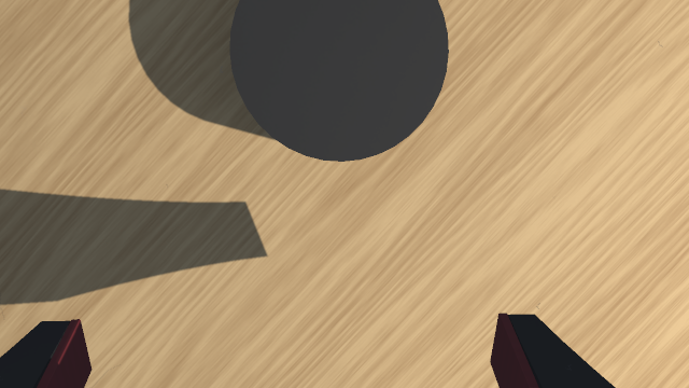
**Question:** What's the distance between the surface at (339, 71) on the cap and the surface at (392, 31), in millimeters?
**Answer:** Approx. 16 mm.

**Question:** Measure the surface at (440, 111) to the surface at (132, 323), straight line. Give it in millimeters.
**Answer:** Approx. 103 mm.

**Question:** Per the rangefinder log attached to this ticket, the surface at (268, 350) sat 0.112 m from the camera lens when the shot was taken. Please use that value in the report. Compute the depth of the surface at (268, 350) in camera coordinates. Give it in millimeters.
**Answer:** 112 mm.

